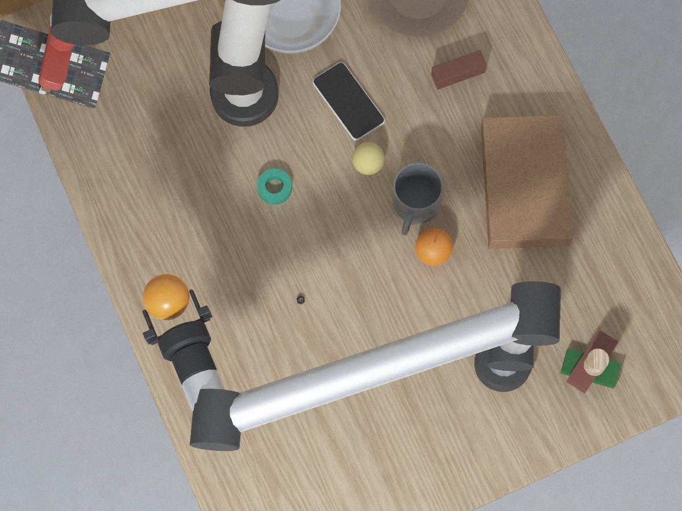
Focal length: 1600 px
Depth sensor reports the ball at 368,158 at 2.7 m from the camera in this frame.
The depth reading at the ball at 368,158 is 2.7 m.
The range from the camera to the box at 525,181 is 2.7 m.
